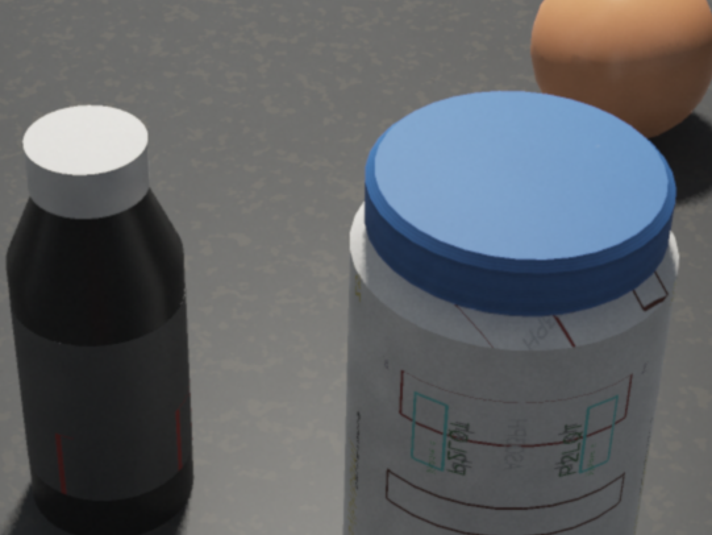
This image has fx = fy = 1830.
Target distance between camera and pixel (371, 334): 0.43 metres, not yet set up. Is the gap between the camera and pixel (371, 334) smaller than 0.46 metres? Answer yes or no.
Yes.
